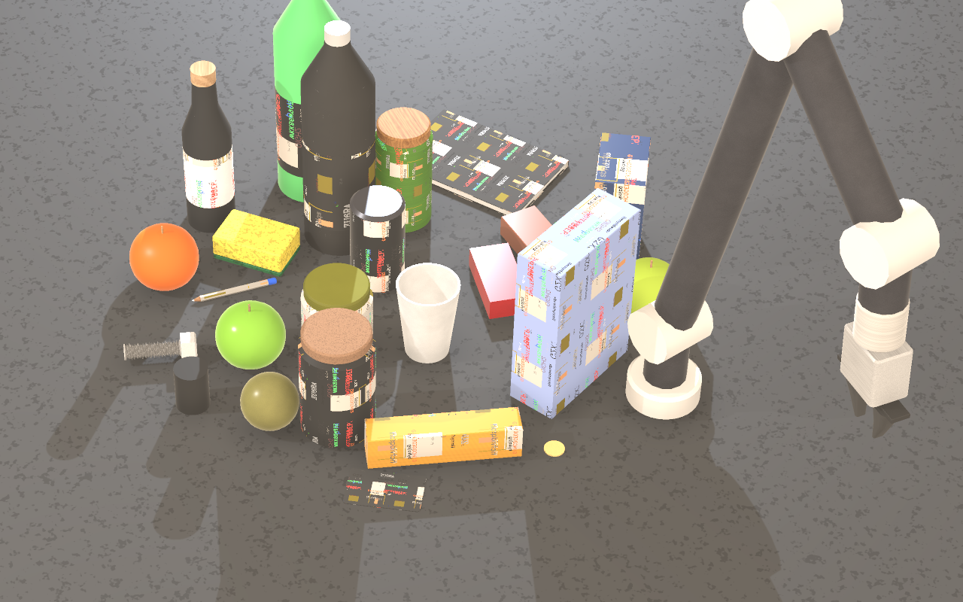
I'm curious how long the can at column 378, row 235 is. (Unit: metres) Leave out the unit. 0.13
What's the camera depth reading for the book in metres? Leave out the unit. 3.09
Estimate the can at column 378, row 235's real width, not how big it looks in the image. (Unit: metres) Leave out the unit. 0.06
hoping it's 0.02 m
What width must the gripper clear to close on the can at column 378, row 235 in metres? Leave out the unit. 0.06
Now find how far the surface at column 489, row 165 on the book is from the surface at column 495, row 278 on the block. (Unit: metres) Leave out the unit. 0.24
